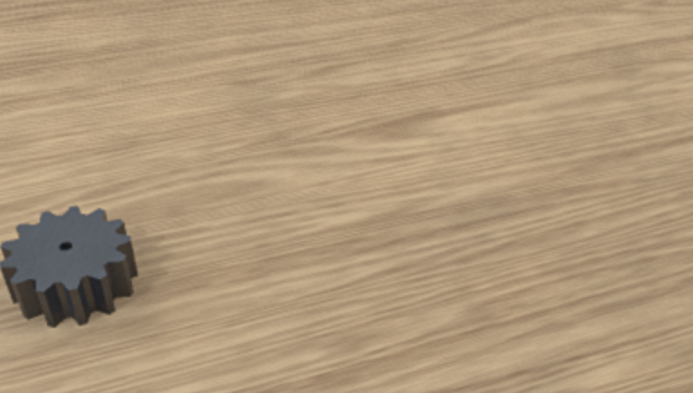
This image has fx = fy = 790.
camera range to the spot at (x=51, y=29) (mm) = 519
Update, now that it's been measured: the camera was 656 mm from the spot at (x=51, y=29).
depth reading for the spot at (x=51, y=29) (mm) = 656
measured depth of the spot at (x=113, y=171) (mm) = 515
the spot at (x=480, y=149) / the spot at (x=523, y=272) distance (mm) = 121
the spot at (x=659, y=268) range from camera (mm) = 459
